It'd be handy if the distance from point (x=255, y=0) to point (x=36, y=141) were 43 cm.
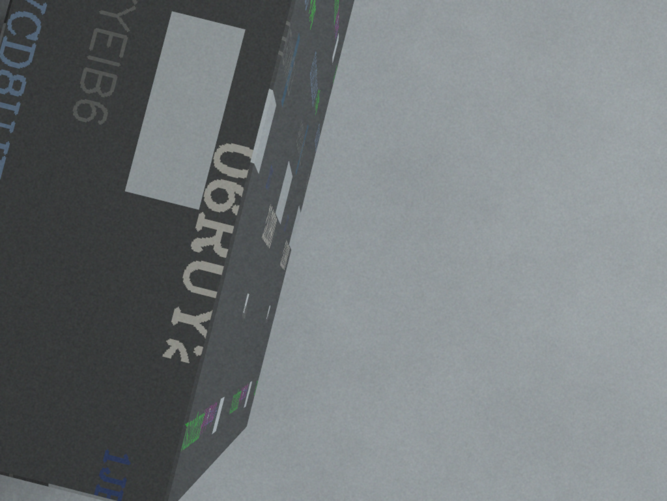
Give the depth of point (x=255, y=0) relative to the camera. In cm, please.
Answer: 29.7 cm, roughly.
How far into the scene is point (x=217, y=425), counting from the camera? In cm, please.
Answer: Approximately 38.8 cm.
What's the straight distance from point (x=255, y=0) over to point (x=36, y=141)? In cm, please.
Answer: Around 5.7 cm.
